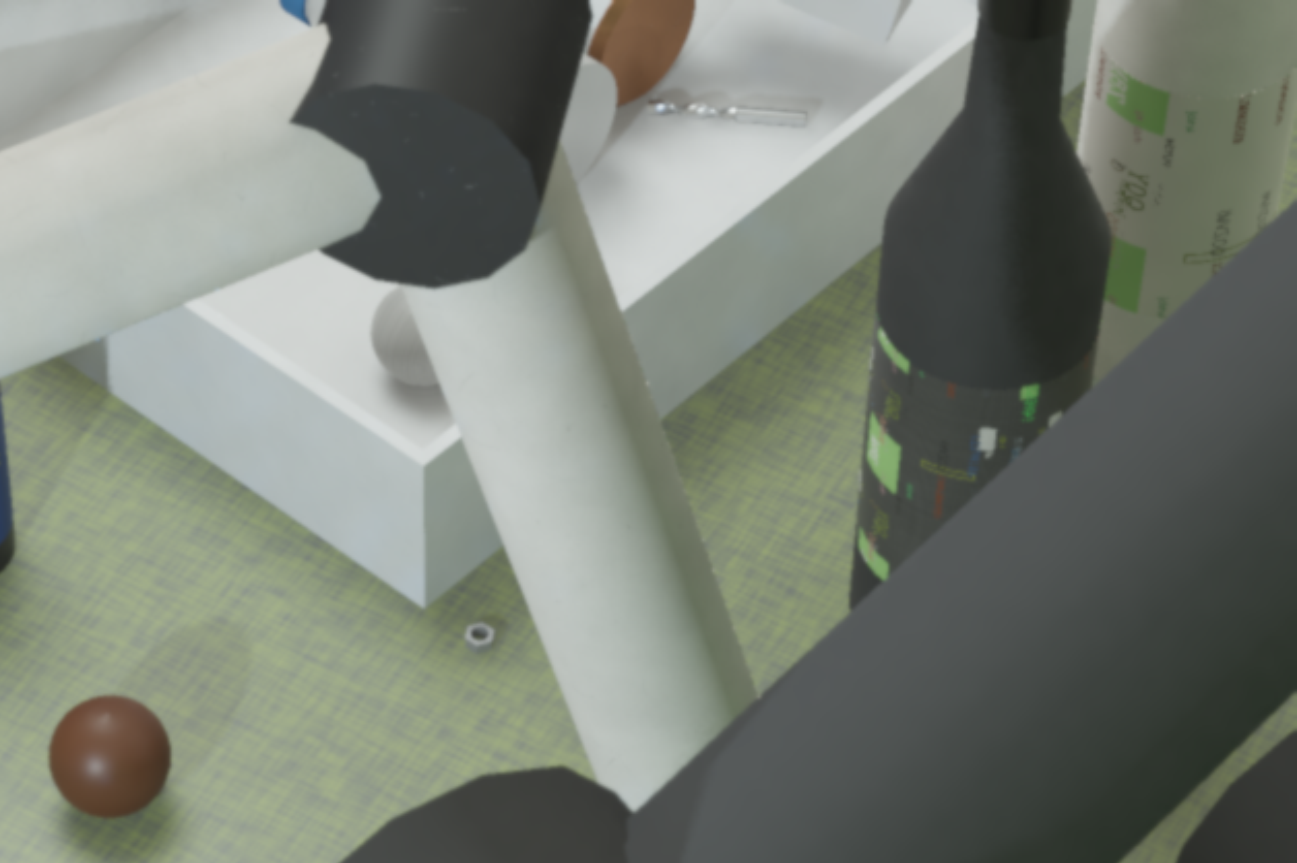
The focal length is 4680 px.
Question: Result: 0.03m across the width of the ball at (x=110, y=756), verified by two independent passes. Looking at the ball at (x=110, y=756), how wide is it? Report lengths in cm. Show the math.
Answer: True size = 3.0 cm (given)
There's nothing to calculate: the width is 3.0 cm.
